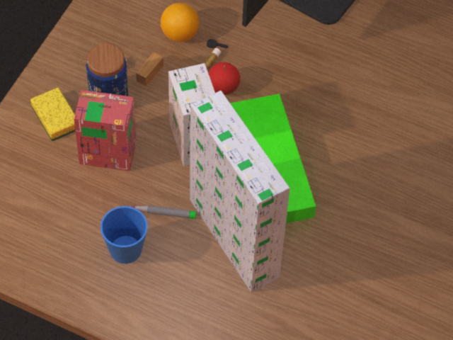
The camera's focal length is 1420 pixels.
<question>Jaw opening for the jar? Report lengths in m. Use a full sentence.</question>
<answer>The span of the jar from edge to edge is 0.07 m.</answer>
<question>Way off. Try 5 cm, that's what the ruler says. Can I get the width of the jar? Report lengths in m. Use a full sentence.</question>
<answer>In reality, the jar is 0.05 m wide.</answer>
